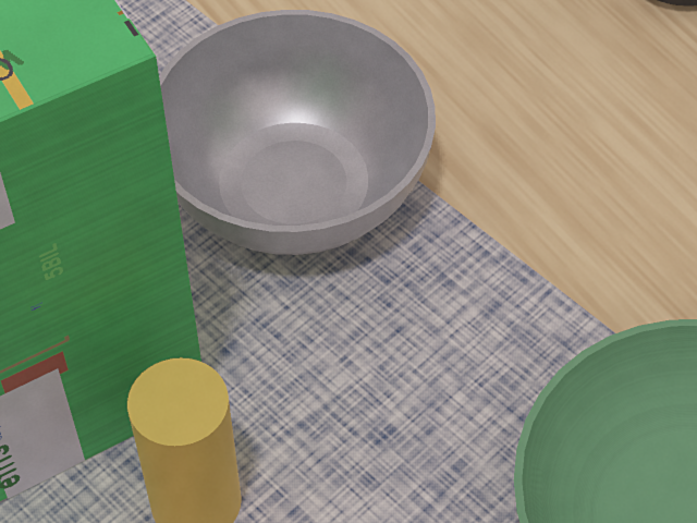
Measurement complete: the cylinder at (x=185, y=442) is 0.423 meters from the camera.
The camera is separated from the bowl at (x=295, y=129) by 0.56 meters.
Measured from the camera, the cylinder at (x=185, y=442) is 0.423 meters away.
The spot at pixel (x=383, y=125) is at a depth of 0.548 meters.
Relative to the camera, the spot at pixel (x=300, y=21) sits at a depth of 0.546 meters.
